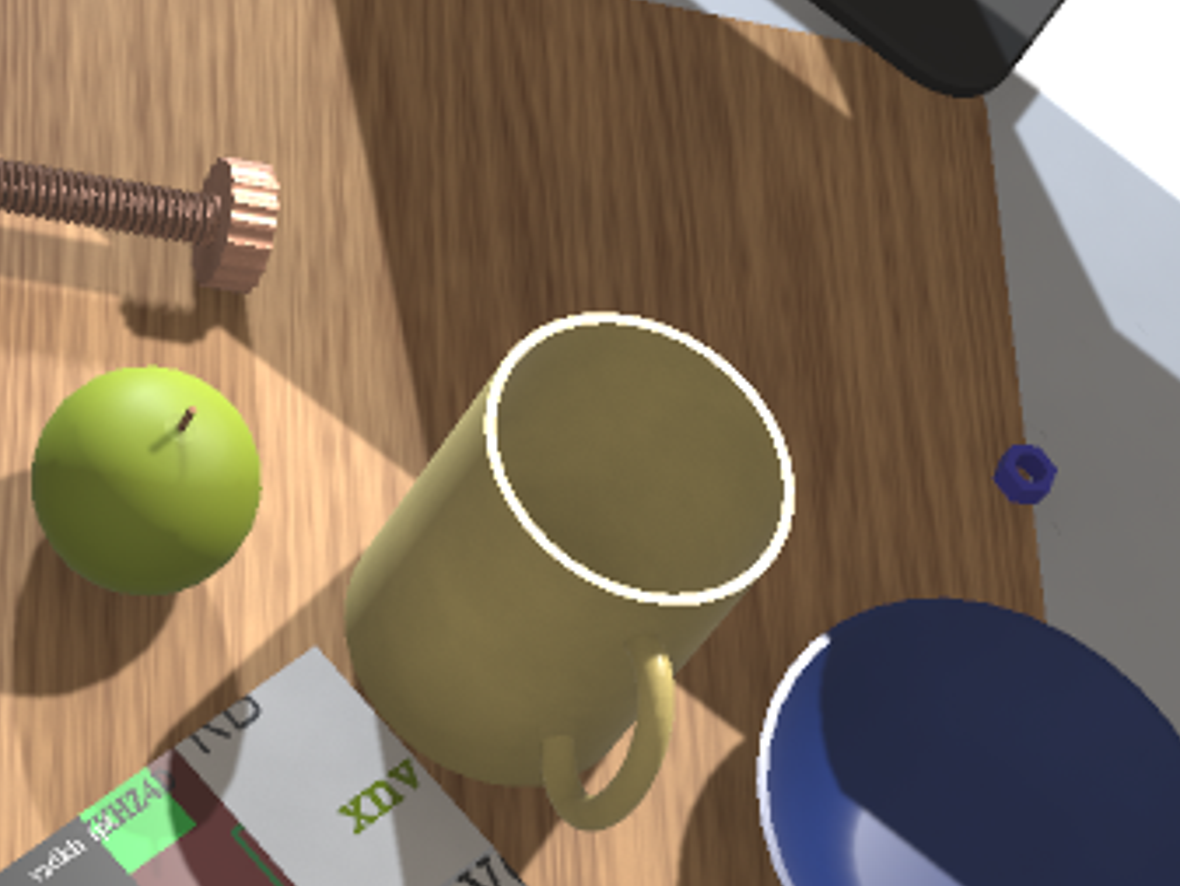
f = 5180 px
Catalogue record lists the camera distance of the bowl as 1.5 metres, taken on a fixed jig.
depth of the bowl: 1.5 metres
